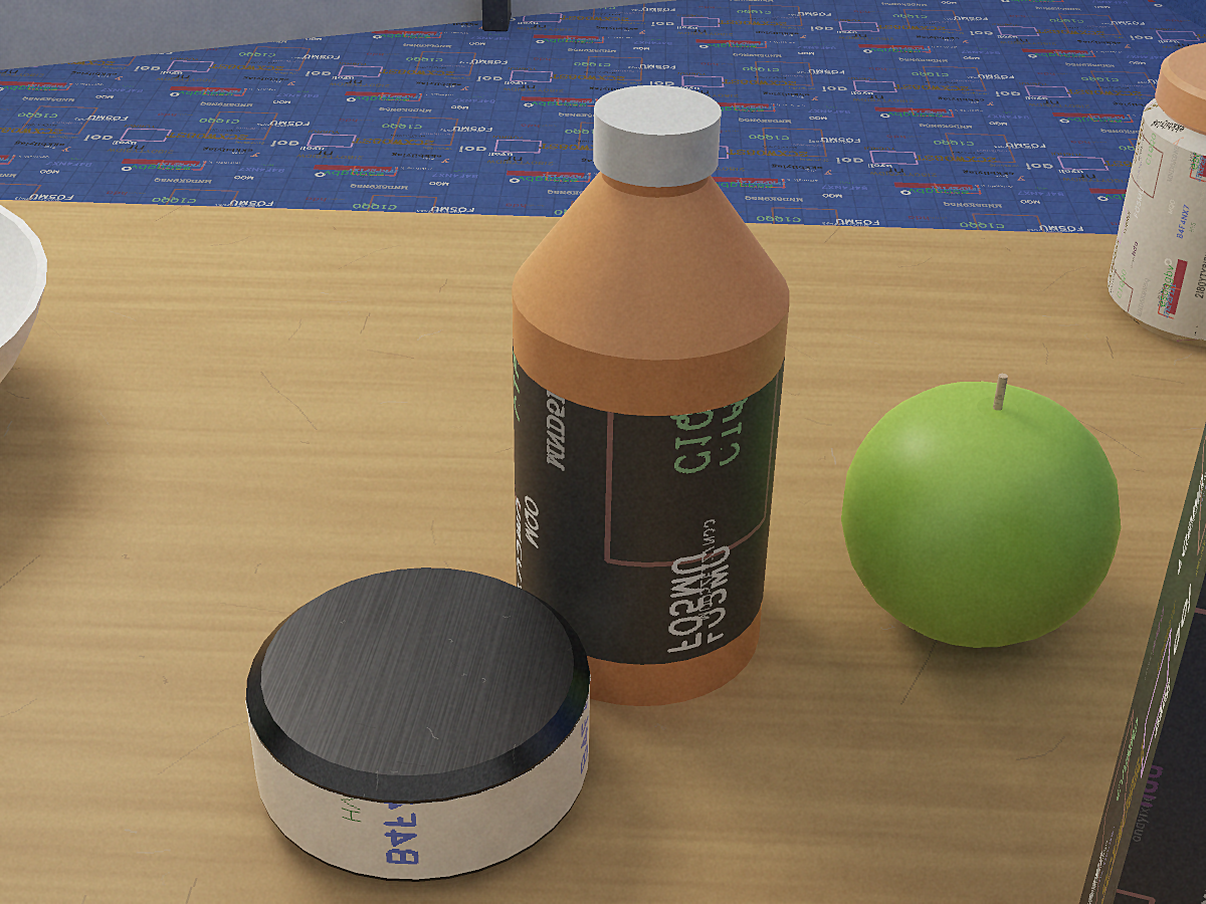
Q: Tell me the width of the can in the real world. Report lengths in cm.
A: 8.1 cm.
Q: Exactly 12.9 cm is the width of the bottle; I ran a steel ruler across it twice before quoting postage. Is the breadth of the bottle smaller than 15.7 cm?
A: Yes.
